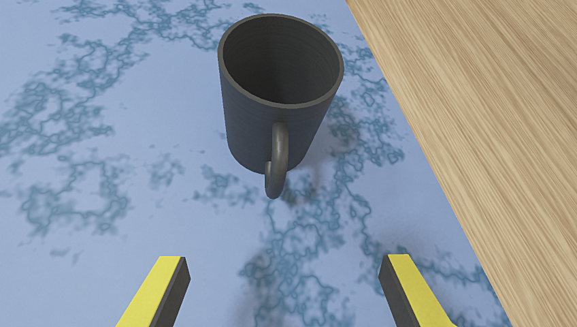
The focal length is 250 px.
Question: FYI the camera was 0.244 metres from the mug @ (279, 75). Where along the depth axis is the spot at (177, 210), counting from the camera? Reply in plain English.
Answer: That's 0.224 metres.

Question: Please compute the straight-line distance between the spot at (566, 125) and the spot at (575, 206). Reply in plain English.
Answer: 0.506 metres

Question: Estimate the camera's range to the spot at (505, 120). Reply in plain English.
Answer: That's 1.334 metres.

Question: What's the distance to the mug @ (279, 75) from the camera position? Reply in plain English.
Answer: That's 0.244 metres.

